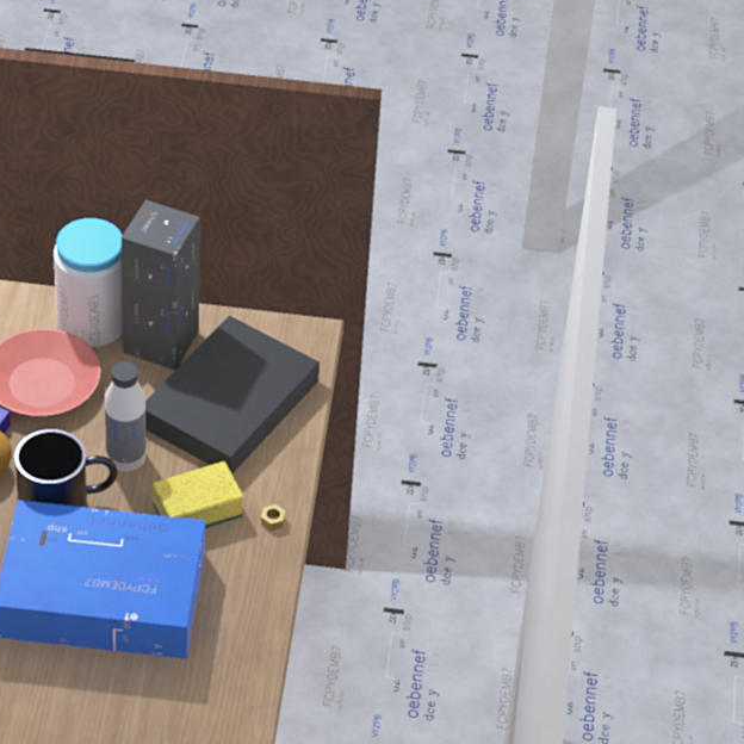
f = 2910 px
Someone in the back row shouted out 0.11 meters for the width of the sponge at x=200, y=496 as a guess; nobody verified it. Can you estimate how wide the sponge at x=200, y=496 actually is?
0.07 meters
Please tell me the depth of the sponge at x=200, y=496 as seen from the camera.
3.36 meters
